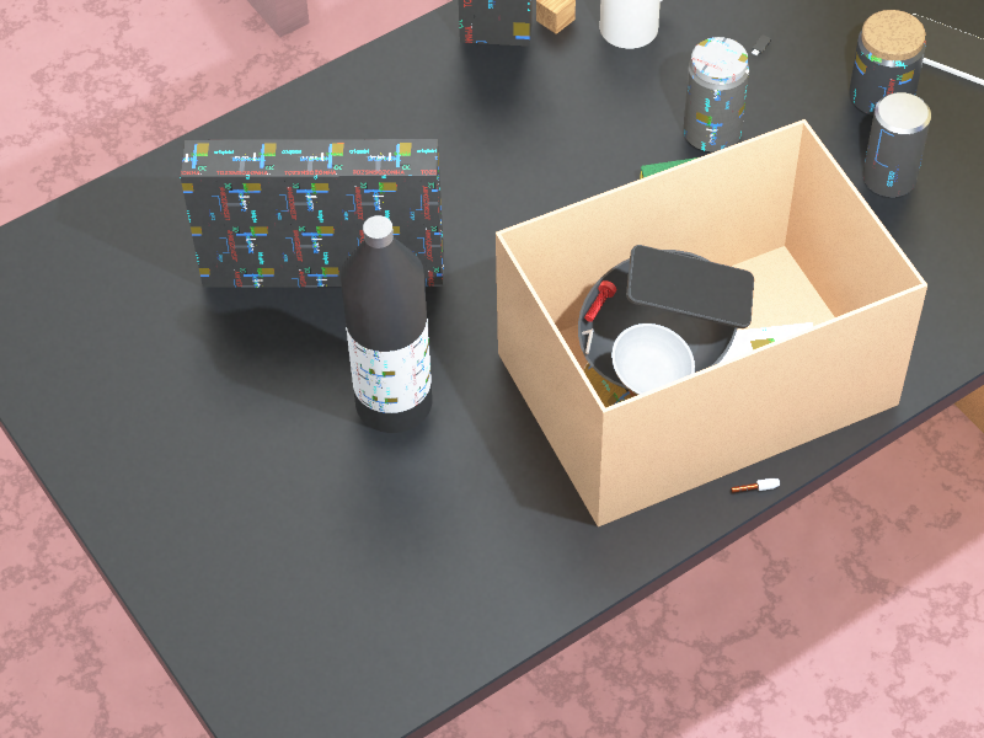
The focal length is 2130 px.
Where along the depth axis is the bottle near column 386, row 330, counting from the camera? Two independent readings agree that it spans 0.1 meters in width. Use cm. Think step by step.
True size = 10.0 cm (as stated)
Edge pixels: (346, 327), (426, 321)
Apparent size = √((426 - 346)² + (327 - 321)²) = 80 px
Depth = focal length × true size / apparent size = 2130 × 10.0 / 80 = 266.2 cm
